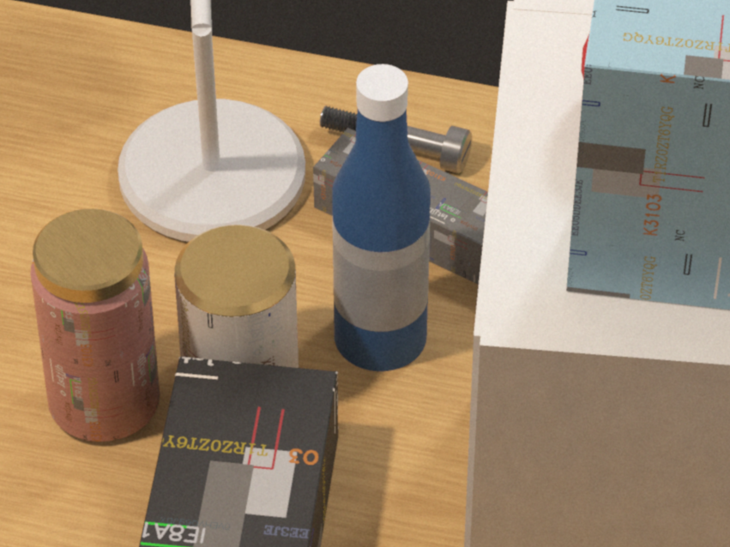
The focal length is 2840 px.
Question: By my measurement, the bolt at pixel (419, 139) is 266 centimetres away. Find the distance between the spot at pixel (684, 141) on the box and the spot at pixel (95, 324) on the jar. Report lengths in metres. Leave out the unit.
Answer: 0.67

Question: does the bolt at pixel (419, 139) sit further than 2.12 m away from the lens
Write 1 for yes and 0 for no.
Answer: 1

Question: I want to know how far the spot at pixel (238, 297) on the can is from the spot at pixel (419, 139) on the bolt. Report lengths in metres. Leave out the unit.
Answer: 0.36

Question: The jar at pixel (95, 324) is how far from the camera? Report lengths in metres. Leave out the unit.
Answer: 2.33

